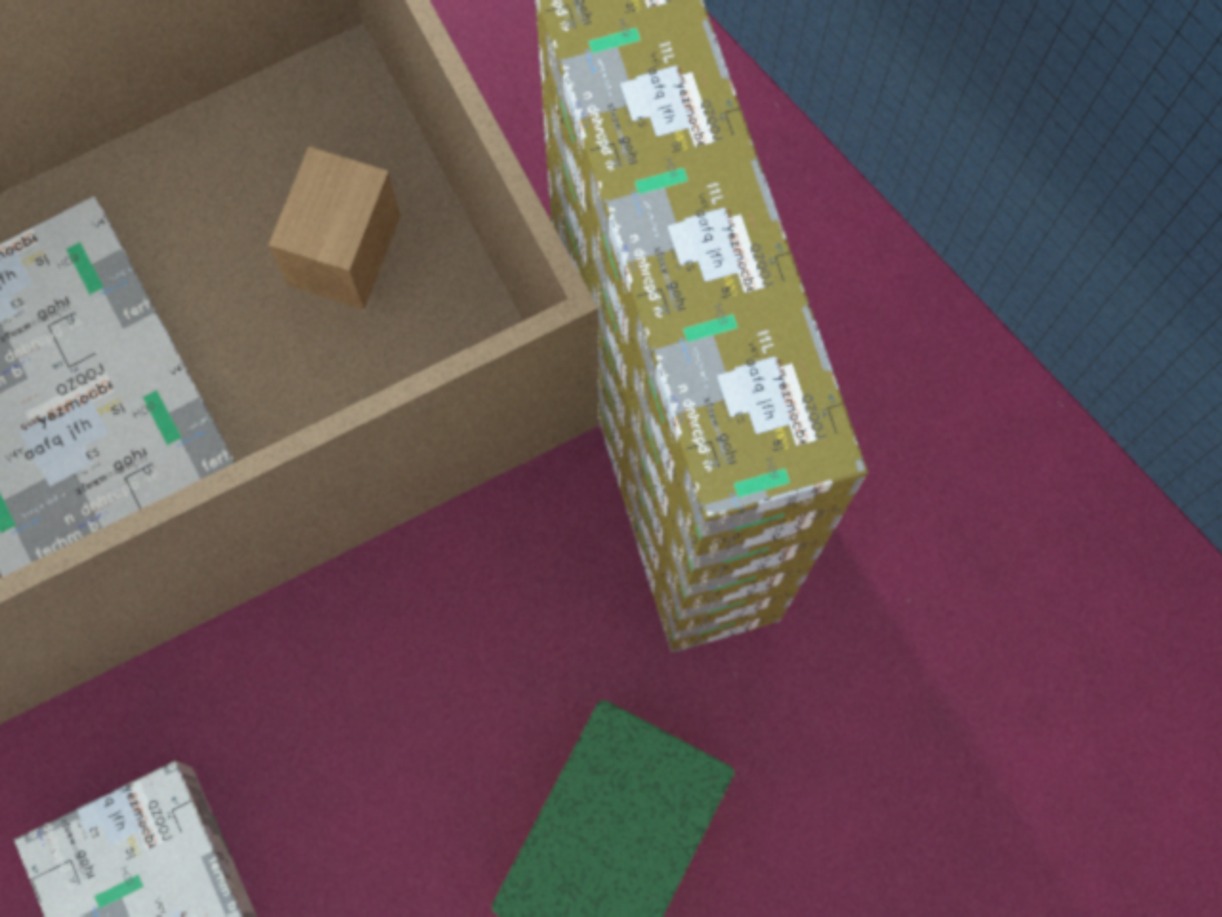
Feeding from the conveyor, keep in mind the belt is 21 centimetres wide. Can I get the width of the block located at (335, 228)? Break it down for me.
Depth ≈ 84.7 cm
Edges: (285, 207), (386, 247)
Span in pixels = √((386 - 285)² + (247 - 207)²) = 109 px
Focal length ≈ 1750 px
Actual span = depth × span in pixels / focal length = 84.7 × 109 / 1750 = 5.3 cm
